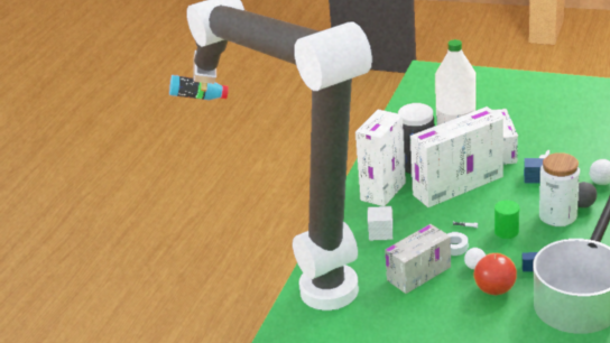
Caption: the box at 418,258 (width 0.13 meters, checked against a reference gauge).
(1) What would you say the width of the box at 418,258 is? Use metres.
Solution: 0.13 meters
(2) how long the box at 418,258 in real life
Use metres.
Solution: 0.2 meters
